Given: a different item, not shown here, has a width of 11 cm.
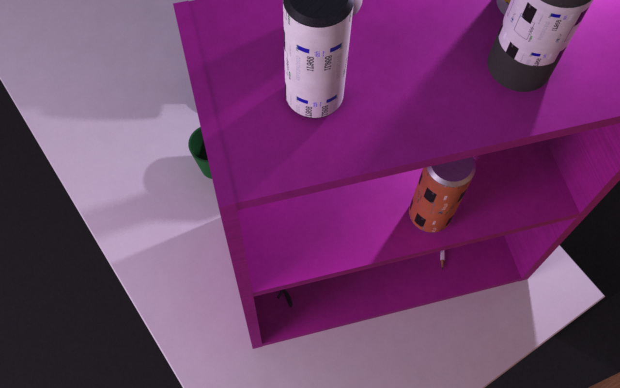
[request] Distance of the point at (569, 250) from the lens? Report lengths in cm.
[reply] Roughly 167.3 cm
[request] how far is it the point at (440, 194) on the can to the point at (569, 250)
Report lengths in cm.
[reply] Roughly 104.7 cm
